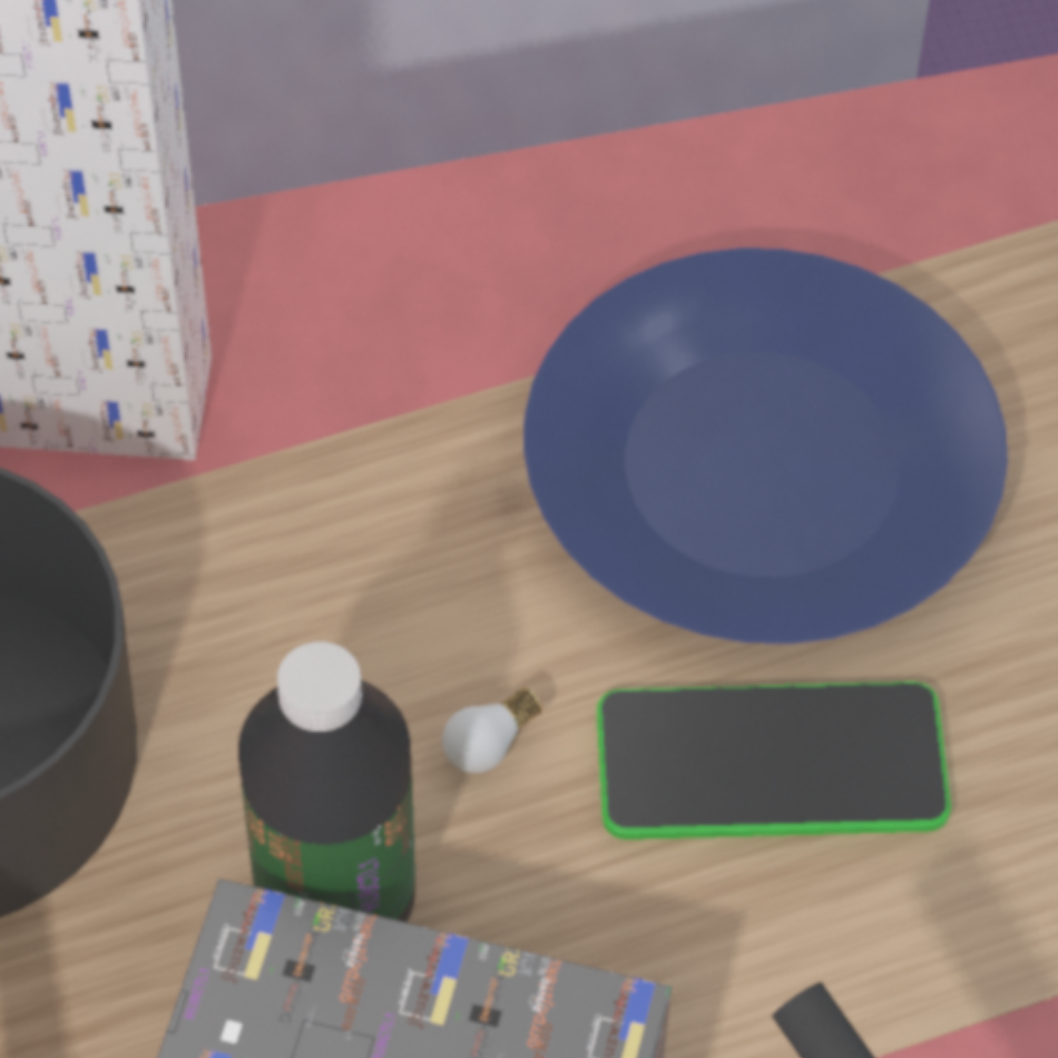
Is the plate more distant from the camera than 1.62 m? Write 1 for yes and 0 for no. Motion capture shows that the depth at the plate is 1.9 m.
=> 1
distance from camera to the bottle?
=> 1.6 m.
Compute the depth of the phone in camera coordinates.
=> It's 1.79 m away.
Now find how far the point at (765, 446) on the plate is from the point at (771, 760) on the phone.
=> Straight line: 0.21 m.
